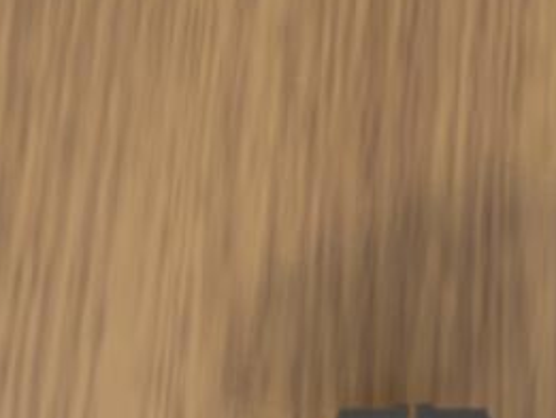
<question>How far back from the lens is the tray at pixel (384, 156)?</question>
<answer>approx. 0.113 metres</answer>
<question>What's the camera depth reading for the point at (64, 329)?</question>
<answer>approx. 0.113 metres</answer>
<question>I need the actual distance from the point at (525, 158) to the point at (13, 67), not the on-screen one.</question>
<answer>approx. 0.078 metres</answer>
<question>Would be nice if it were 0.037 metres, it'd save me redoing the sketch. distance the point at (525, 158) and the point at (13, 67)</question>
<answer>approx. 0.078 metres</answer>
